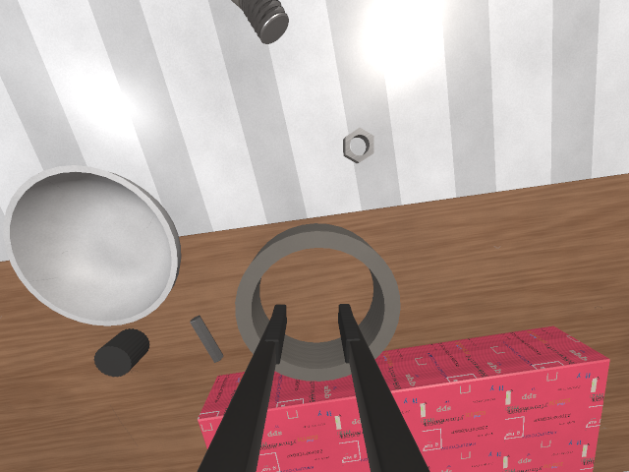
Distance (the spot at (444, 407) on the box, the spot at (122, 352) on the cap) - 7.7 inches.
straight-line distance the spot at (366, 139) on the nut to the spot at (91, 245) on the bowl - 6.9 inches.
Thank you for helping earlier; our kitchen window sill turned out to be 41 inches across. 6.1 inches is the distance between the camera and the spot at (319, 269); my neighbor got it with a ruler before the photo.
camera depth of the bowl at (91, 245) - 5.6 inches.
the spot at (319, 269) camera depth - 6.1 inches.
